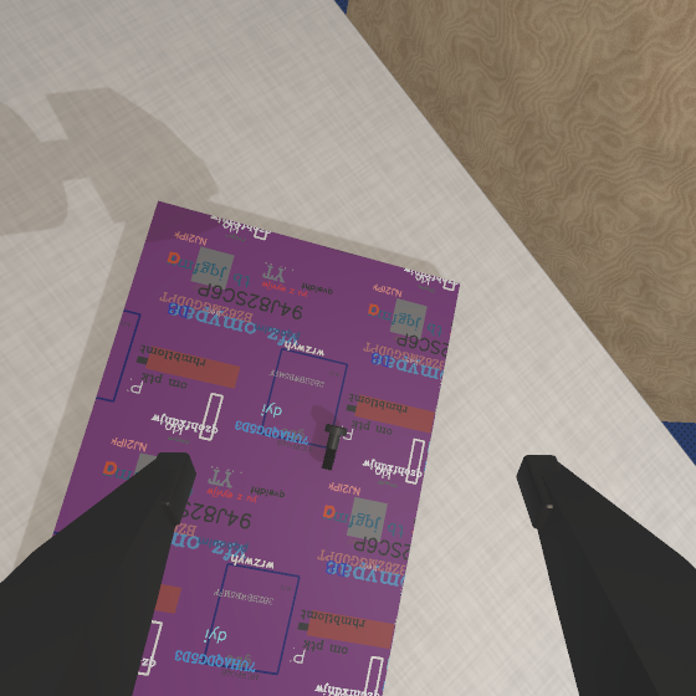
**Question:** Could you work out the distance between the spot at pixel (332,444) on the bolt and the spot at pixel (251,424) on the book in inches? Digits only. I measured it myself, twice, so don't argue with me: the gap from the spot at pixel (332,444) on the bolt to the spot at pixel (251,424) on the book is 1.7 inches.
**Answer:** 1.7

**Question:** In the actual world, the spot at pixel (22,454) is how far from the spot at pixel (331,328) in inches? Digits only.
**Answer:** 6.7

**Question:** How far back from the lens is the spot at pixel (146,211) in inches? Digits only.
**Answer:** 9.7

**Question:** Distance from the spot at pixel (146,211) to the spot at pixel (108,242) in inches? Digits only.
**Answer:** 1.1

